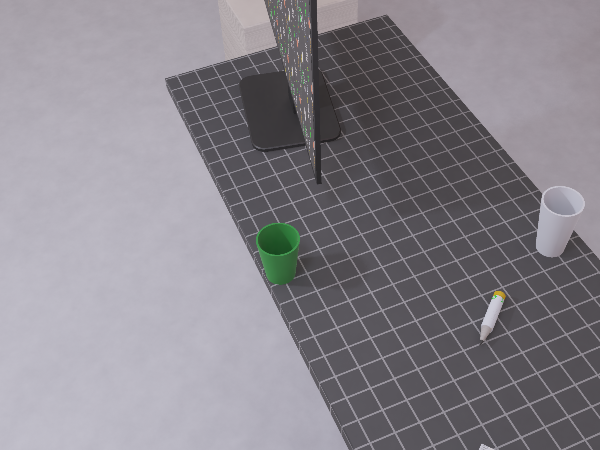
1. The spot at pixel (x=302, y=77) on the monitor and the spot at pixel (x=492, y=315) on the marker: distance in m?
0.47 m
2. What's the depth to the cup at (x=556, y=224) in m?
1.29 m
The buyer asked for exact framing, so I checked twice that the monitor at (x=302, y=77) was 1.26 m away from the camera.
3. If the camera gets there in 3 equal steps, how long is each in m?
0.42 m
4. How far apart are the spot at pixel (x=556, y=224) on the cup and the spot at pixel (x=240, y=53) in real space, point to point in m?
1.35 m
